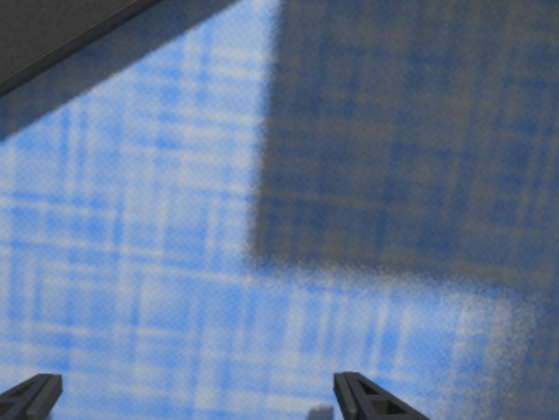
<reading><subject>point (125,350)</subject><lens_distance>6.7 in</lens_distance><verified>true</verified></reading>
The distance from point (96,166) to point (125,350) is 2.3 in.
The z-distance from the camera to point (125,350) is 6.7 in.
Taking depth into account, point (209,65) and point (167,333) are 3.3 in apart.
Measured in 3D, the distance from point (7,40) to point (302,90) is 3.2 in.
